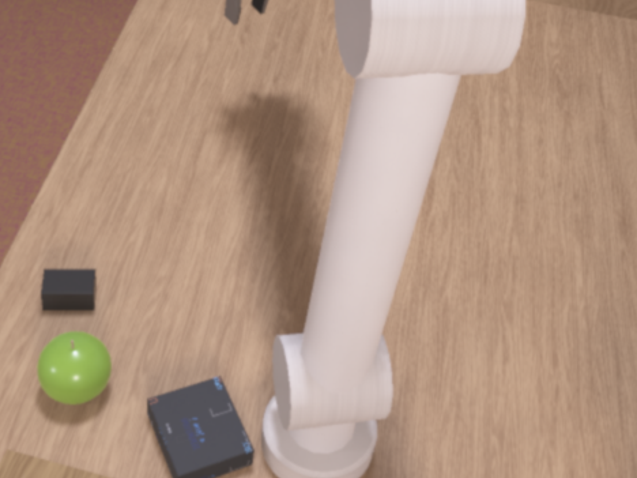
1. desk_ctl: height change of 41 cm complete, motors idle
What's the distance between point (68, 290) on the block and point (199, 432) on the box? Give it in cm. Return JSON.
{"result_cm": 22}
